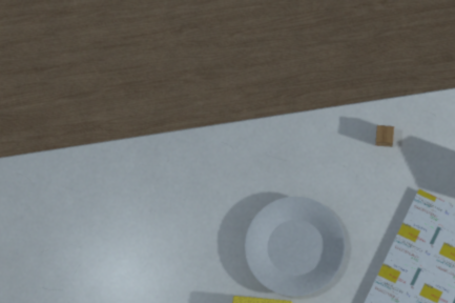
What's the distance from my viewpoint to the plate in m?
around 1.91 meters
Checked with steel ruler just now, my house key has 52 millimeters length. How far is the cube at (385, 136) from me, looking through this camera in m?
around 1.91 meters
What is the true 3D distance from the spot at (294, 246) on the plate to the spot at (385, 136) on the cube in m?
around 0.25 meters
